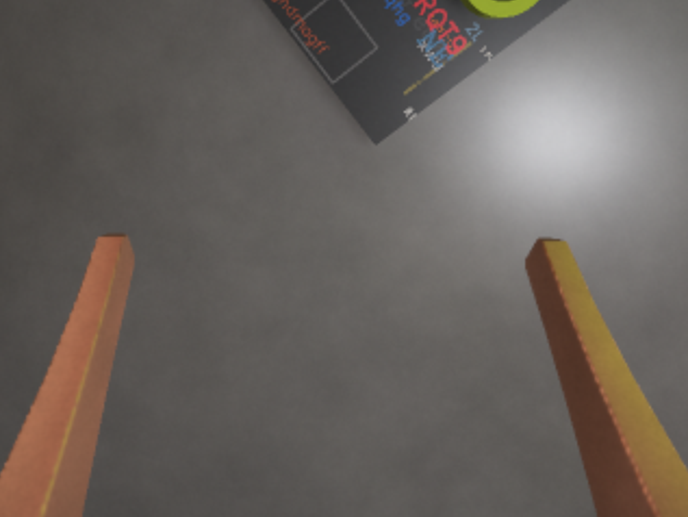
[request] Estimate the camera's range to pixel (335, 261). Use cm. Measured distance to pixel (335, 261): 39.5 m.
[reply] 39.5 m can't be right. It looks like about 39.5 cm.
